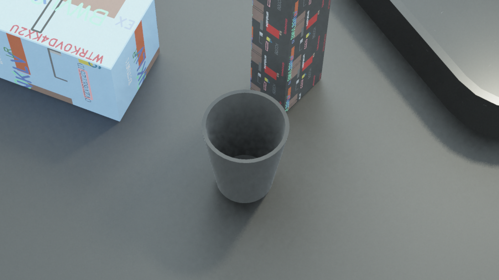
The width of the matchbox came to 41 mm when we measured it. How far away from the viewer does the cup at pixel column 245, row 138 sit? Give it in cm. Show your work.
Actual size ≈ 6.1 cm
Edge pixels: (202, 131), (280, 157)
Apparent size = √((280 - 202)² + (157 - 131)²) = 82 px
Focal length ≈ 1030 px
Depth = focal length · actual size / apparent size = 1030 · 6.1 / 82 = 76.6 cm
